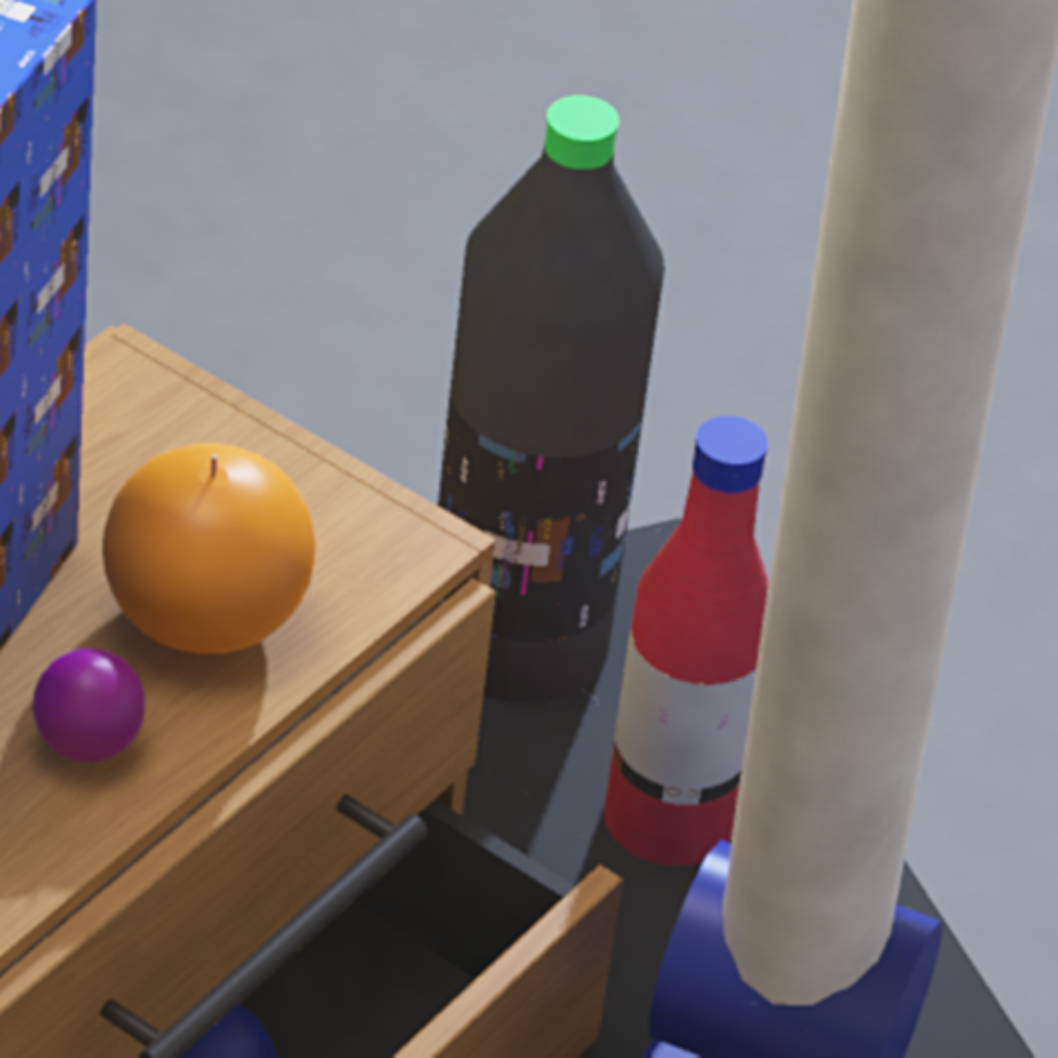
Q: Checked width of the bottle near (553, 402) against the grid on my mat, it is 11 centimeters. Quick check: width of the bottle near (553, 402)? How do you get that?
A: Real size = 11.0 cm (given)
Answer: 11.0 cm
